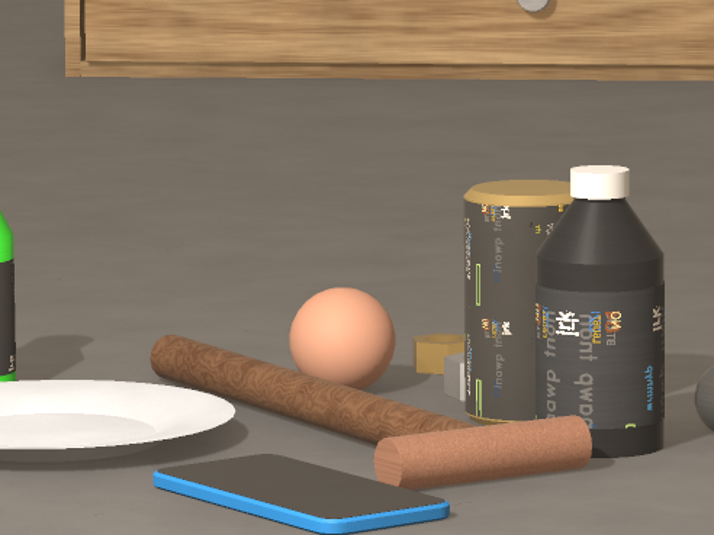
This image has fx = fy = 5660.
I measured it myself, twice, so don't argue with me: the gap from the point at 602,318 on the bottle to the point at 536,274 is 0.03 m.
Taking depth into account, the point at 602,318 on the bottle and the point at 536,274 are 0.03 m apart.
